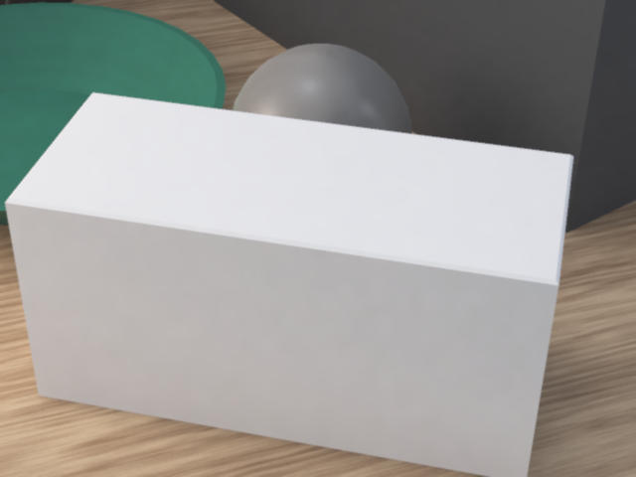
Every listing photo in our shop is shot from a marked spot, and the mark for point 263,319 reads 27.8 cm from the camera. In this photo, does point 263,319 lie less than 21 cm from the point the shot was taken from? No
